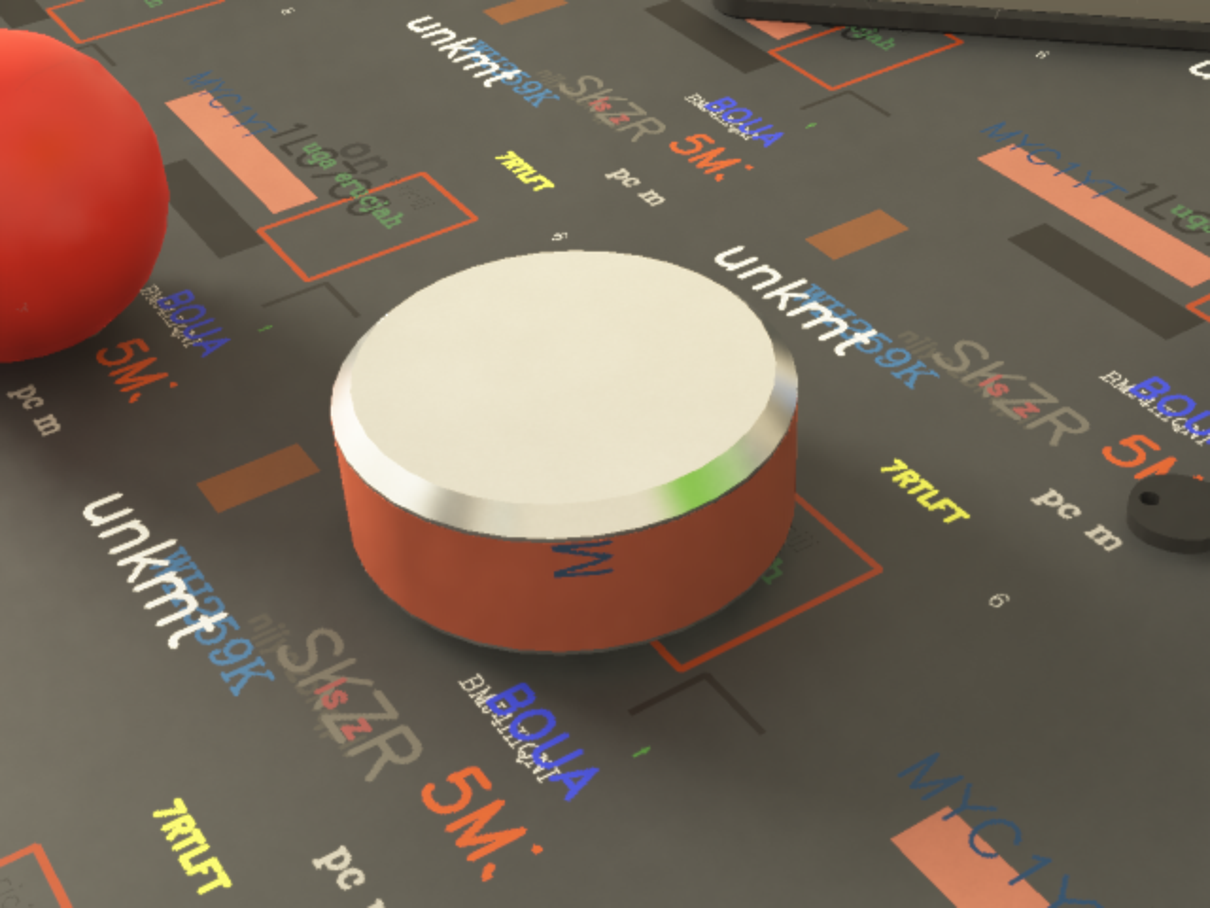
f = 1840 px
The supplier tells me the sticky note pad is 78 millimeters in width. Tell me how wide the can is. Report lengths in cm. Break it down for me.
Depth ≈ 32.4 cm
Endpoints: (337, 453), (795, 453)
Size in pixels = 795 - 337 = 458 px
Actual size = depth × size in pixels / focal length = 32.4 × 458 / 1840 = 8.1 cm
